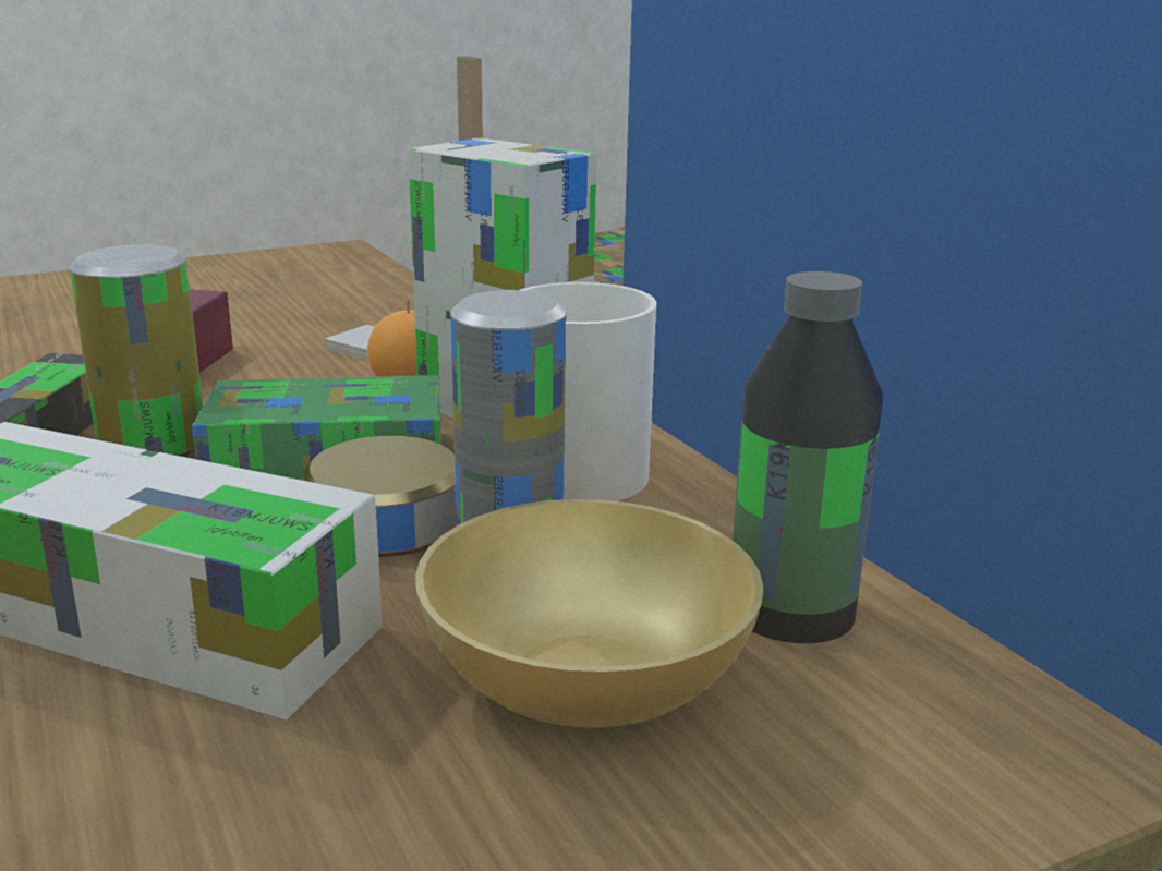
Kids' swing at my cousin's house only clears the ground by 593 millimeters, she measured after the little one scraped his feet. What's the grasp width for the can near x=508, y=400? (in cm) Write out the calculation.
Distance ≈ 52.6 cm
Endpoints: (454, 408), (564, 405)
Size in the image = √((564 − 454)² + (408 − 405)²) = 110 px
Focal length ≈ 1140 px
True size = distance × size in the image / focal length = 52.6 × 110 / 1140 = 5.1 cm
